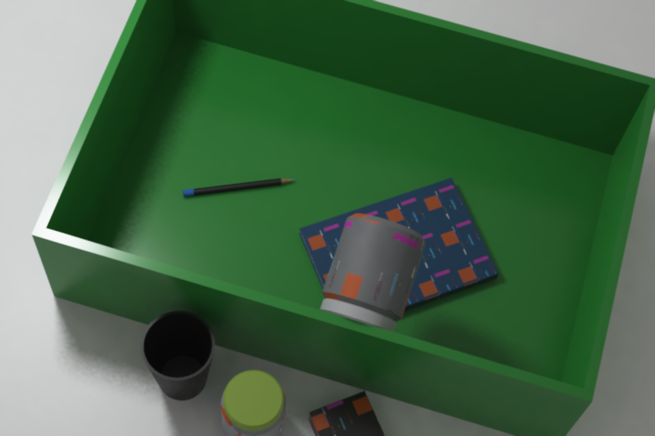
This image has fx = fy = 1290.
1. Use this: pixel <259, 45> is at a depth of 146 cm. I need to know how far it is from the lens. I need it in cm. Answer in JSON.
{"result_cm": 146}
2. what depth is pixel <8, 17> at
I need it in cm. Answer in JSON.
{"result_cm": 149}
